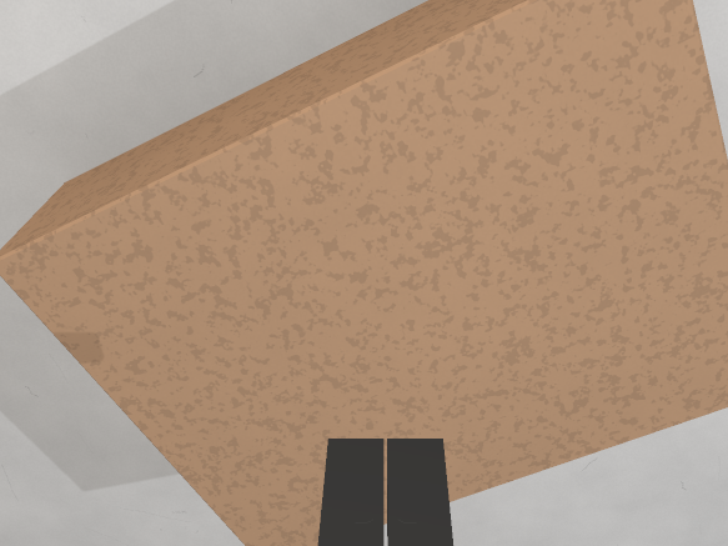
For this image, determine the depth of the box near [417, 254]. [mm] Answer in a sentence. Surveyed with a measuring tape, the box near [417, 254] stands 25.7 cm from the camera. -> That's 257 mm.
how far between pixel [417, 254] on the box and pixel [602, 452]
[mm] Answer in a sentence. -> It comes to 238 mm.
